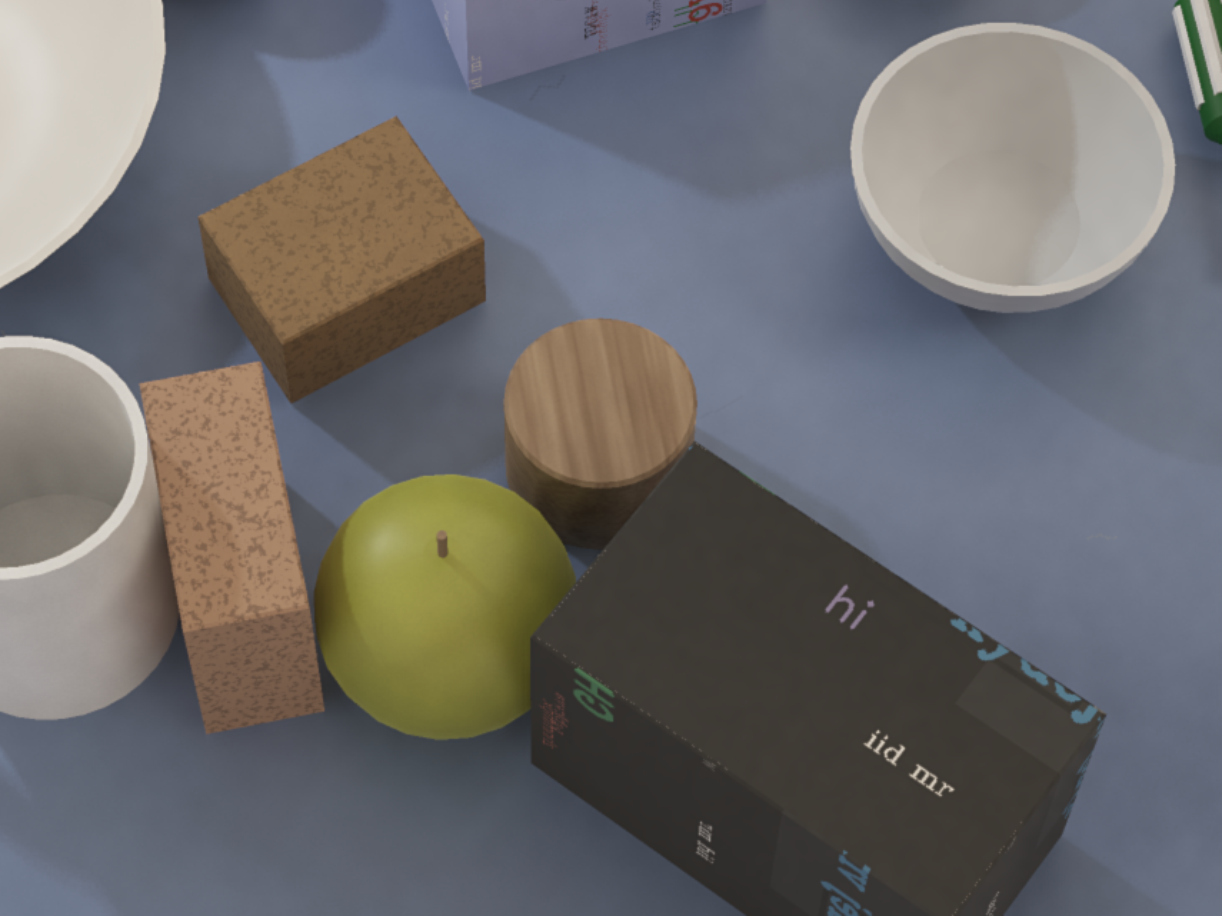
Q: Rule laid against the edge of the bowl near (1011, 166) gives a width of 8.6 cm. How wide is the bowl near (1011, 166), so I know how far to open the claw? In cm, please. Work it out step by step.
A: Real size = 8.6 cm (as stated)
Answer: 8.6 cm
